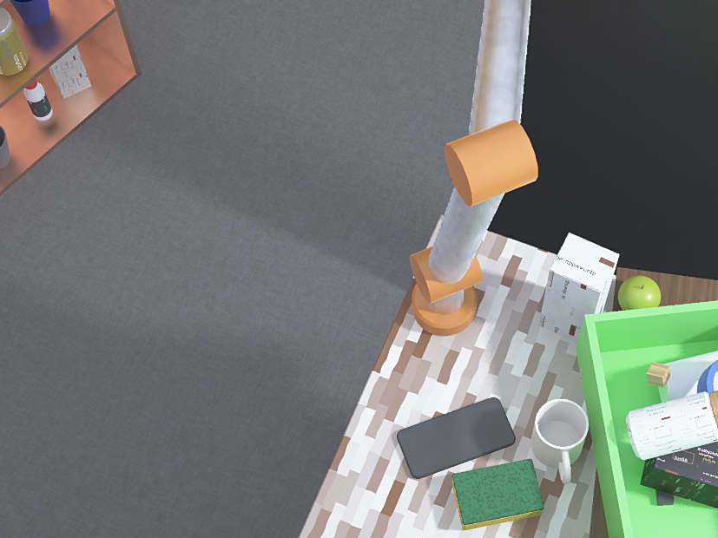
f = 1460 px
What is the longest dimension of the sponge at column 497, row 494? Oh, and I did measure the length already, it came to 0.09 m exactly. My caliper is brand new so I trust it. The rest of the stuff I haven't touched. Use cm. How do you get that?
Physical size ≈ 9.0 cm (from the question)
No estimate is needed, so the answer is 9.0 cm.
